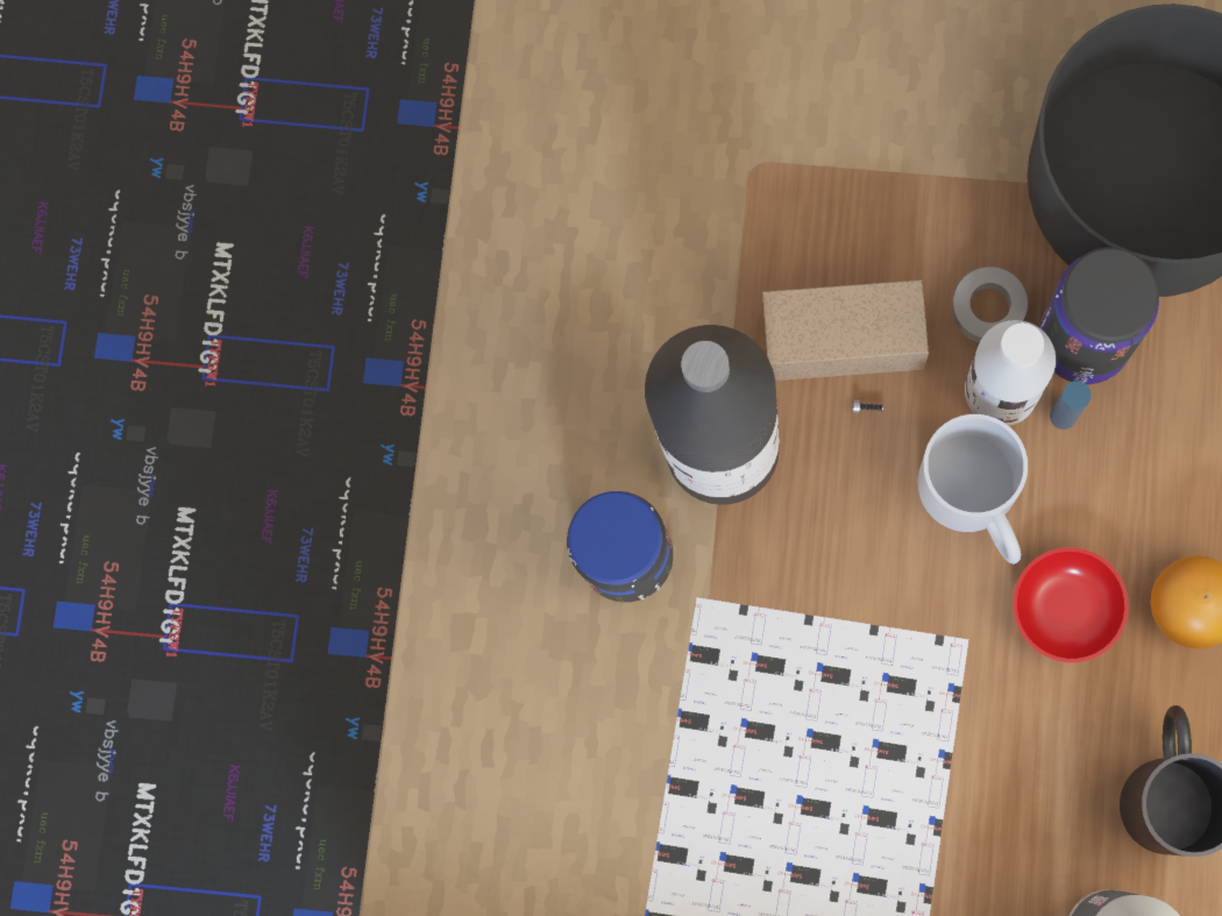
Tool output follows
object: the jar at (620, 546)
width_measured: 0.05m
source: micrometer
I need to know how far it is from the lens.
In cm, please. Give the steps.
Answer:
Physical span = 5.0 cm (from the question)
Endpoints: (576, 568), (663, 525)
Apparent span = sqrt((663 - 576)^2 + (568 - 525)^2) = 97 px
Focal length: about 2160 px
Depth = focal length * physical span / apparent span = 2160 * 5.0 / 97 = 111.3 cm
